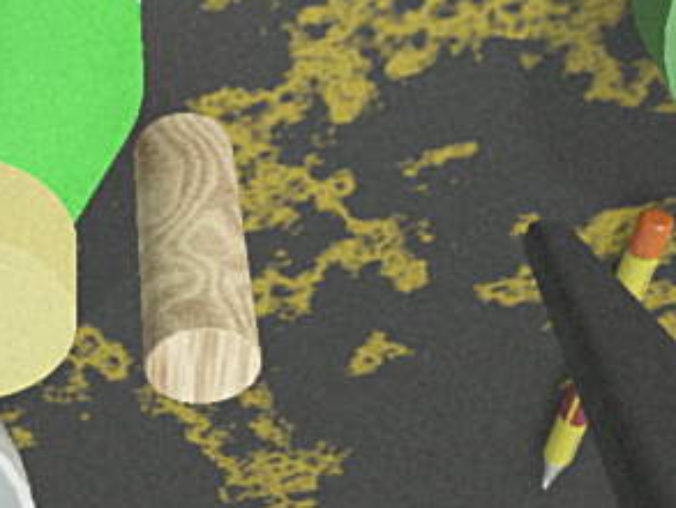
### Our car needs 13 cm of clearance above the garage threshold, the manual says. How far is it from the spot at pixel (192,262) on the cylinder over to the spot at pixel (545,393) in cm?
17.3 cm.

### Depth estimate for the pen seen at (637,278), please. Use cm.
37.4 cm.

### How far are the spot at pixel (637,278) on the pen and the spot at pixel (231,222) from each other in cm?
13 cm.

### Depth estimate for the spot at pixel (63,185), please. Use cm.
15.7 cm.

